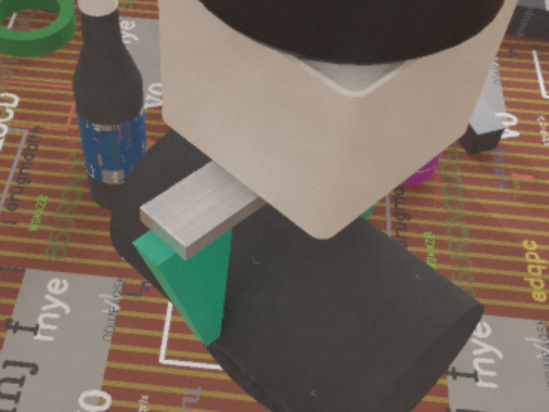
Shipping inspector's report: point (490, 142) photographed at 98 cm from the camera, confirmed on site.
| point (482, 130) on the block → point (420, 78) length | 80.2 cm. |
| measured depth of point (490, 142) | 98 cm. |
